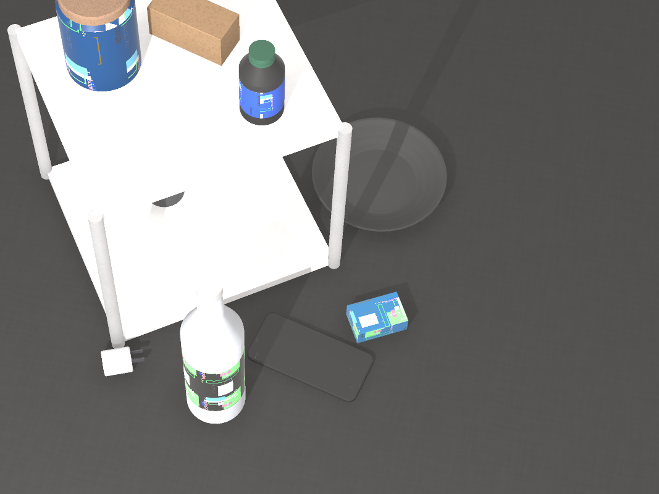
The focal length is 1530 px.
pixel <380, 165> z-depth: 2.16 metres.
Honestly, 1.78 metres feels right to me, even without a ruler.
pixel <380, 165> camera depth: 2.16 metres.
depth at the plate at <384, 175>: 2.15 metres.
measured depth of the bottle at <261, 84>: 1.73 metres.
